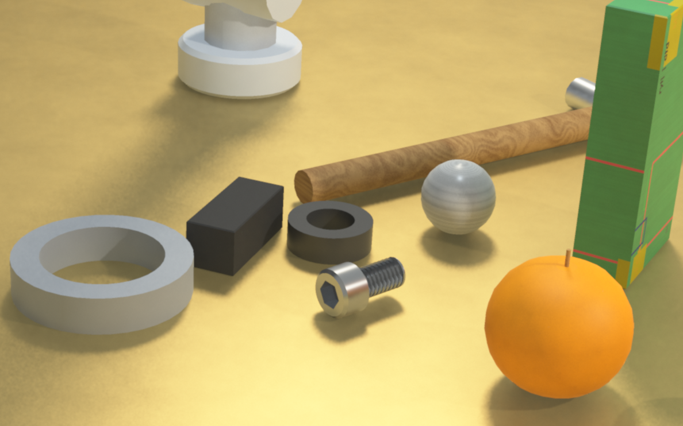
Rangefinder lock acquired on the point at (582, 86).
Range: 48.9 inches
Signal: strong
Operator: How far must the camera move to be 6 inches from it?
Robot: Going by the figure you gave, it's 42.9 inches.
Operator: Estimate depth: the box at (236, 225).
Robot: The depth is 37.6 inches.
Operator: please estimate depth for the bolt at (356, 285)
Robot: It's 35.7 inches away.
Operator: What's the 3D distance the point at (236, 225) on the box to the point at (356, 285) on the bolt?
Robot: It comes to 3.8 inches.
